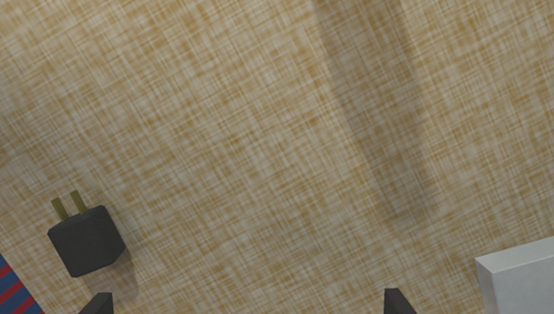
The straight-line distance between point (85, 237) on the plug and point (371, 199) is 177mm.
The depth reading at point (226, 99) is 223mm.
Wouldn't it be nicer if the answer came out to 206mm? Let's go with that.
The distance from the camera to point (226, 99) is 223mm.
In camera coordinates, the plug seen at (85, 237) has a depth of 214mm.
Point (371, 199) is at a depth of 238mm.
